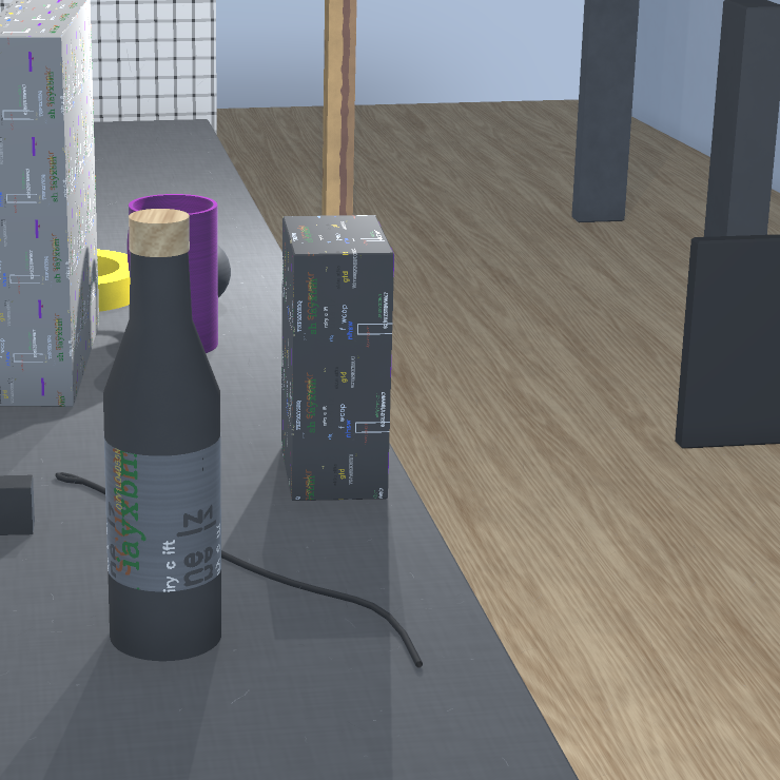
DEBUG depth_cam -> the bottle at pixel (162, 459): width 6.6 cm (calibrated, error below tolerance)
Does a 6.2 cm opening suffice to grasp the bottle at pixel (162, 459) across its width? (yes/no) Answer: no
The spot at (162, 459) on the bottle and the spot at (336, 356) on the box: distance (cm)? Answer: approximately 26.6 cm
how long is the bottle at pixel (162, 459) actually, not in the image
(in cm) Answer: approximately 26.6 cm
